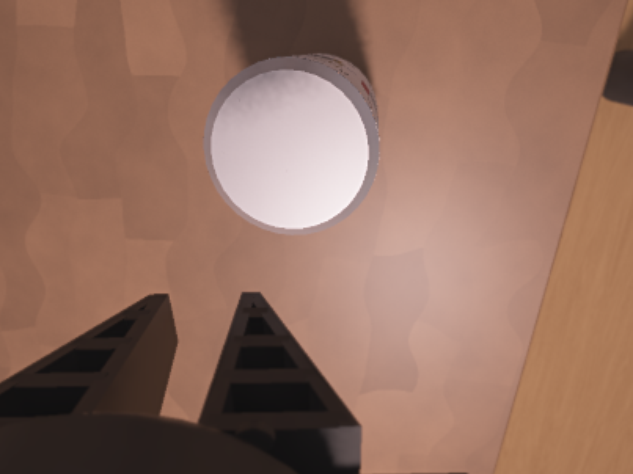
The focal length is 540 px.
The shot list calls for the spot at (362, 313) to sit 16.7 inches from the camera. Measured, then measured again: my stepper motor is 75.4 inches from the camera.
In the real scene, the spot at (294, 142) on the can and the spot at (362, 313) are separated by 7.1 inches, point to point.
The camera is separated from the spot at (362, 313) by 13.9 inches.
